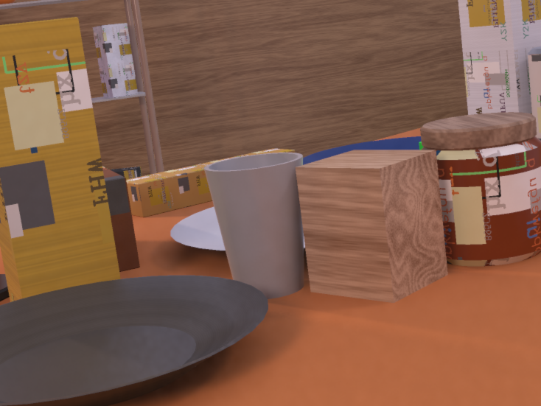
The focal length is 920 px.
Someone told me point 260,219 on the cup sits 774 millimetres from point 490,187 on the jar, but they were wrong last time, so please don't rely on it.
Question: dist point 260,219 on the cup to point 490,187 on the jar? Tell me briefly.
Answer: 155 millimetres or so.

